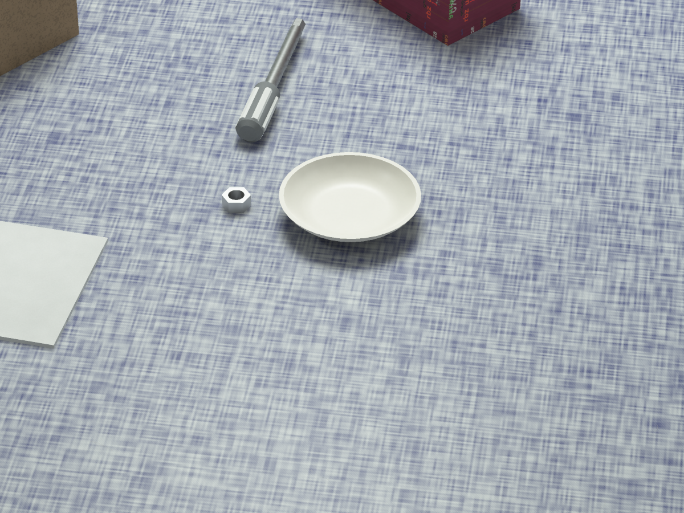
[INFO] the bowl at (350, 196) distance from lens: 1.52 m.
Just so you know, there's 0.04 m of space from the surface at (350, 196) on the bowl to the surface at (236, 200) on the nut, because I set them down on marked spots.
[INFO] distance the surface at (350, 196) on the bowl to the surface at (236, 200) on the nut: 0.04 m.
